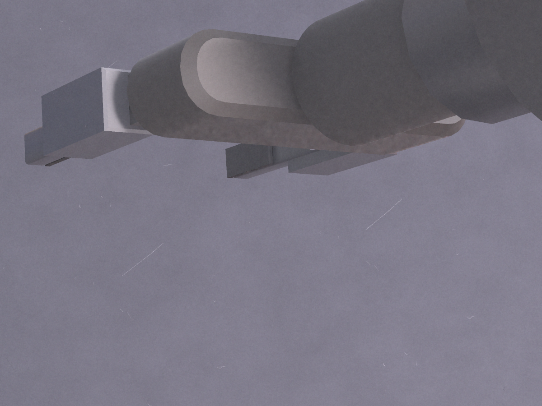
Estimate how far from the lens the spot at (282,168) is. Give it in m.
~1.693 m

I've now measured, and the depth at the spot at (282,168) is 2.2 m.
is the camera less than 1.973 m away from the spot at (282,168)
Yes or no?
no

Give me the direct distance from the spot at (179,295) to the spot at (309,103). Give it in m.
~1.46 m

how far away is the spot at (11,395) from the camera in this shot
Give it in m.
~1.979 m

